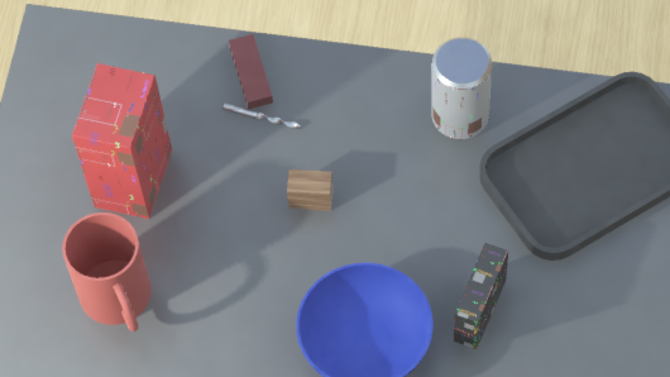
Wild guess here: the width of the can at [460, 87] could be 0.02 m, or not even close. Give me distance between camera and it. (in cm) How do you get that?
True span ~ 6.3 cm
Edge pixels: (433, 87), (490, 88)
Span in pixels = sqrt((490 - 433)**2 + (88 - 87)**2) = 57 px
Focal length ~ 2070 px
Distance = focal length * true span / span in pixels = 2070 * 6.3 / 57 = 228.8 cm
